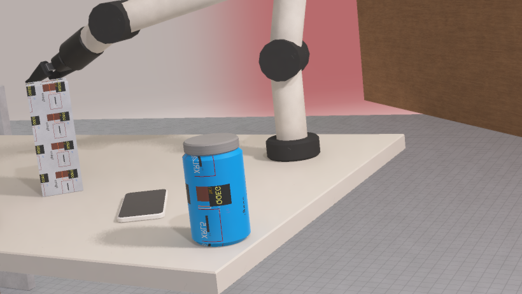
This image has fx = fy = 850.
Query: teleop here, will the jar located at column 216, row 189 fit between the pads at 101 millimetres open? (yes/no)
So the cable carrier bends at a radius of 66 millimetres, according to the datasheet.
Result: Yes
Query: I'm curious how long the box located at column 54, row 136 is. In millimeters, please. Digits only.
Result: 196
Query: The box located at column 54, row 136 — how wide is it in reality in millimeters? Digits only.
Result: 70
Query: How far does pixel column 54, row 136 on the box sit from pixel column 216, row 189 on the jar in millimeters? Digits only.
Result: 463
